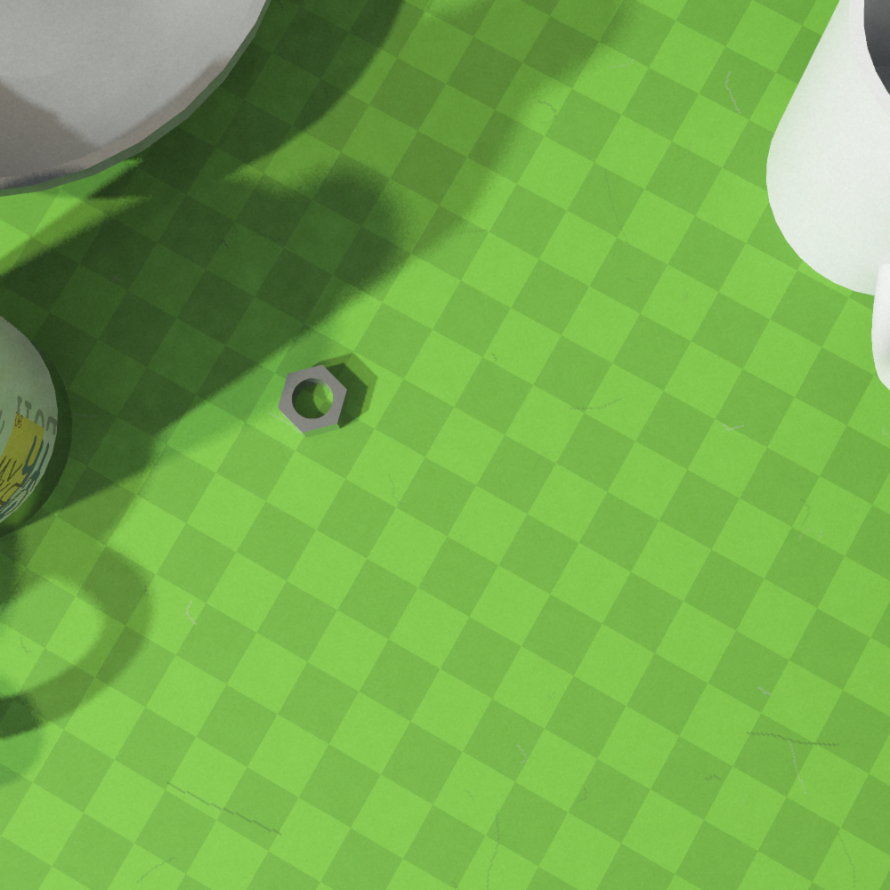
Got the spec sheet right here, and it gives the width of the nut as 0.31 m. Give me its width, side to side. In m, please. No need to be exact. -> 0.31 m can't be right. It looks like about 0.02 m.
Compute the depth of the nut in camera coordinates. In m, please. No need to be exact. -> 0.42 m.
